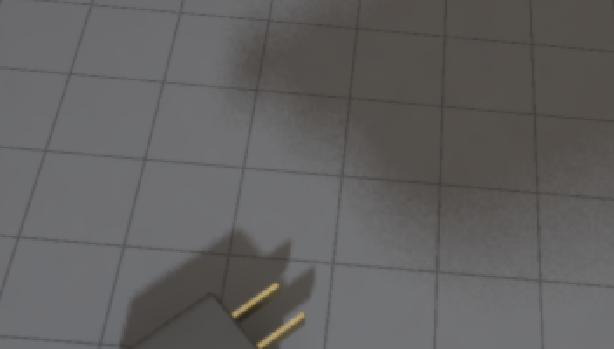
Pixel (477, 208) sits 0.28 meters from the camera.
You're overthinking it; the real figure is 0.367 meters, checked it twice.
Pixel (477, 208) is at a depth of 0.367 meters.
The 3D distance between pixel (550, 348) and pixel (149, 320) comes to 0.167 meters.
